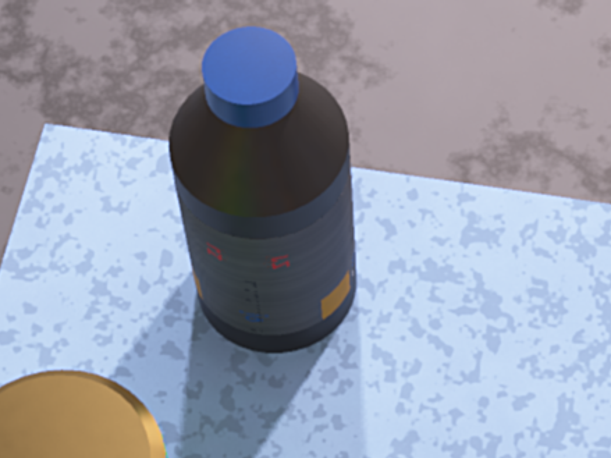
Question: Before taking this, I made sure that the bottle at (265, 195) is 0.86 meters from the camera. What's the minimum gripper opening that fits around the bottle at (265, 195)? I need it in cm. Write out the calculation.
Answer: Distance from the camera = 86.0 cm (your figure)
Edges: (177, 196), (351, 183)
Apparent size = √((351 - 177)² + (196 - 183)²) = 174 px
Focal length ≈ 1960 px
Physical size = distance from the camera × apparent size / focal length = 86.0 × 174 / 1960 = 7.6 cm
